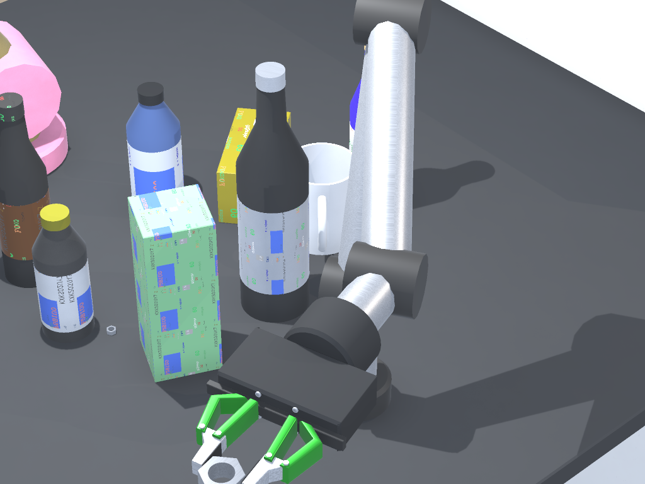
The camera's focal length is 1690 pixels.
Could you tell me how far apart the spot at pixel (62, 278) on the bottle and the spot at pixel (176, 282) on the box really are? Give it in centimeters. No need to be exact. 14 cm.
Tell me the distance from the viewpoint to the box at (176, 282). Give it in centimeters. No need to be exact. 169 cm.
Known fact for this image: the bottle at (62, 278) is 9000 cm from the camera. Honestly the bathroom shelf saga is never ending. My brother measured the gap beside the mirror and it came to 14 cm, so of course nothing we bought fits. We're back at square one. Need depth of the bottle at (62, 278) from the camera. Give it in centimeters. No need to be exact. That 9000 cm doesn't fit this picture. I'd estimate 176 cm.
